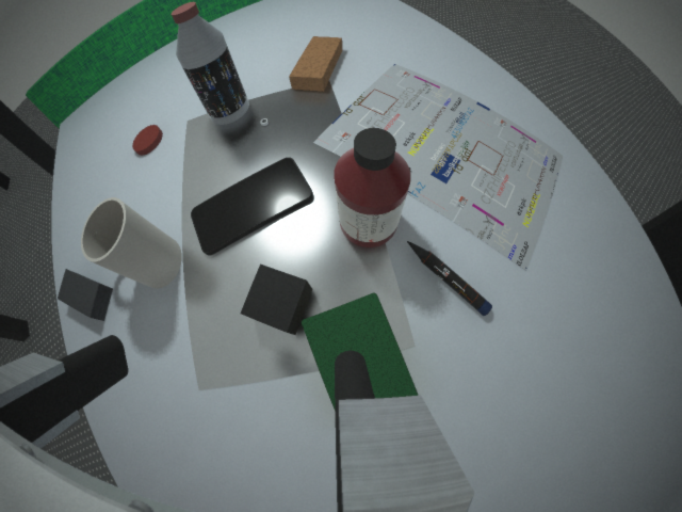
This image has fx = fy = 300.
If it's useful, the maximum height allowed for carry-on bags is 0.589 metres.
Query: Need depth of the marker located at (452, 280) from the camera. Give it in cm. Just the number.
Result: 28
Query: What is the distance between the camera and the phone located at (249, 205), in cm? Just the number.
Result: 32.3
